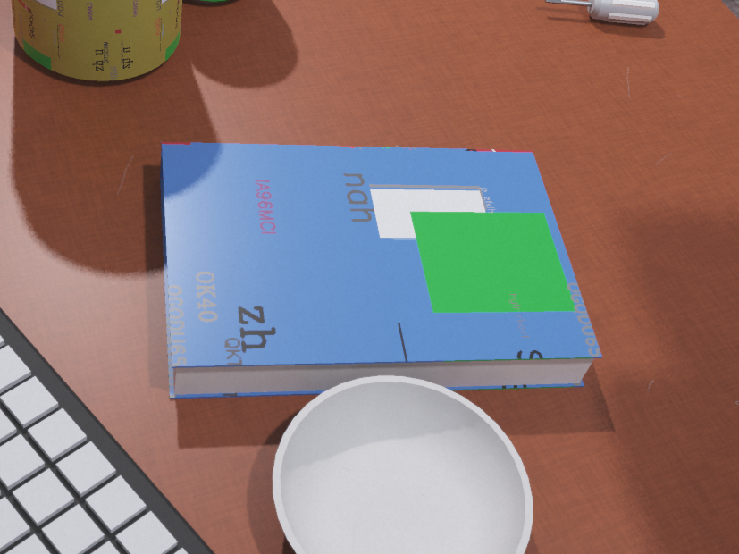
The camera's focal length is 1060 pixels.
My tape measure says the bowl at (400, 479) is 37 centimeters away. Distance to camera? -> Relative to the camera, the bowl at (400, 479) sits at a depth of 37 centimeters.
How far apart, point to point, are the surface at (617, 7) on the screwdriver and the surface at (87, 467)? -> The distance from the surface at (617, 7) on the screwdriver to the surface at (87, 467) is 37.2 centimeters.
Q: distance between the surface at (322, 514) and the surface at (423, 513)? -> The direct distance between the surface at (322, 514) and the surface at (423, 513) works out to 3.5 centimeters.
